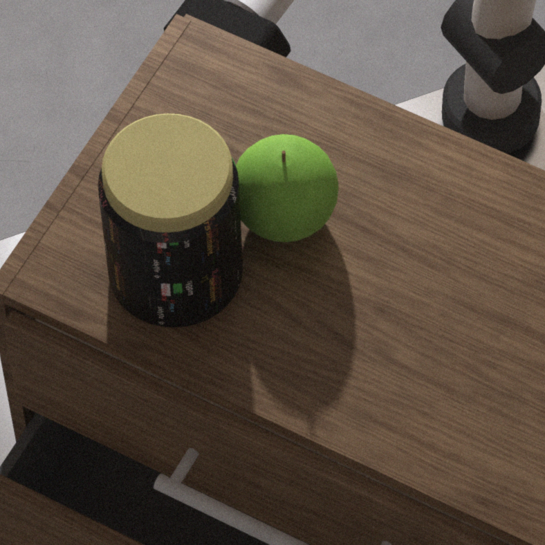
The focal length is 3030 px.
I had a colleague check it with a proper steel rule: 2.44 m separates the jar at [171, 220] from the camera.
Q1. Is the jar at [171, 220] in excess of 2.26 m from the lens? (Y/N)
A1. Y.

